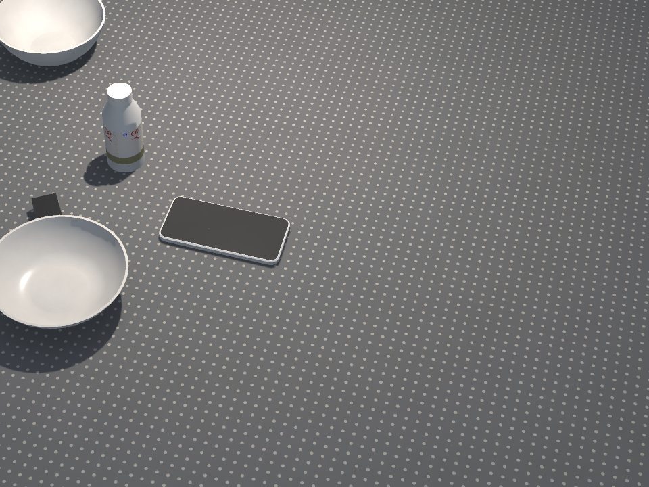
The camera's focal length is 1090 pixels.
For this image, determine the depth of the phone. 132 cm
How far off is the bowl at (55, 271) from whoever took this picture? 129 cm
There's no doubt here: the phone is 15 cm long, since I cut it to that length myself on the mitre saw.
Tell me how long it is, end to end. 15 cm
